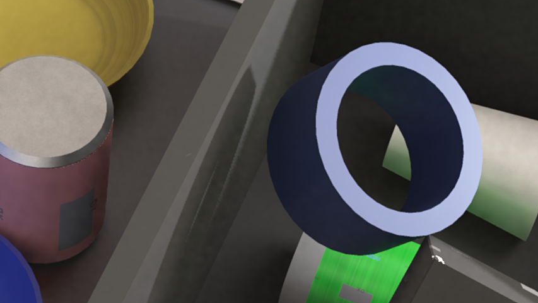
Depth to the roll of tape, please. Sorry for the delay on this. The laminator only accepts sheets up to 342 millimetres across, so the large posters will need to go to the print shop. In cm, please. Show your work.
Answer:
True size ≈ 11.0 cm
Endpoints: (279, 199), (470, 104)
Apparent size = √((470 − 279)² + (199 − 104)²) = 213 px
Focal length ≈ 1920 px
Distance from the camera = focal length × true size ÷ apparent size = 1920 × 11.0 ÷ 213 = 99.2 cm
